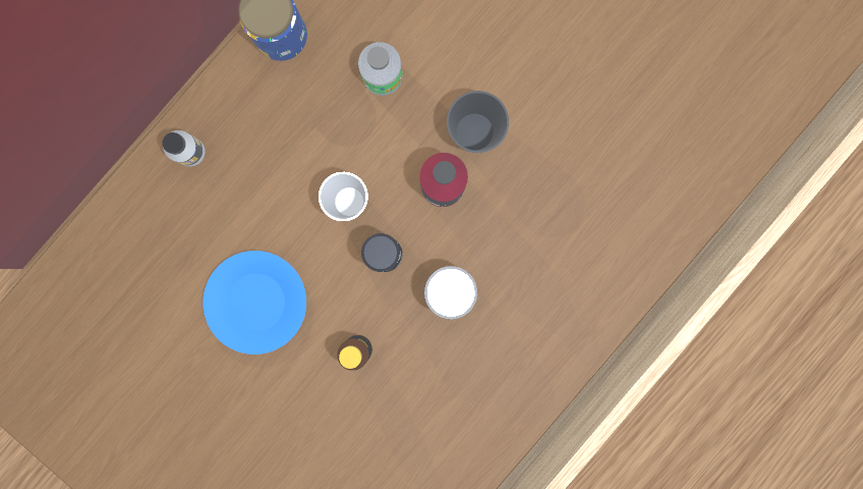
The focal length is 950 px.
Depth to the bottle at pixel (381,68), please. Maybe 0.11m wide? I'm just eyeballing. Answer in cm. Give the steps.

Real size ≈ 5.9 cm
Edge pixels: (361, 75), (400, 62)
Apparent size = √((400 - 361)² + (75 - 62)²) = 41 px
Depth = focal length × real size / apparent size = 950 × 5.9 / 41 = 136.7 cm
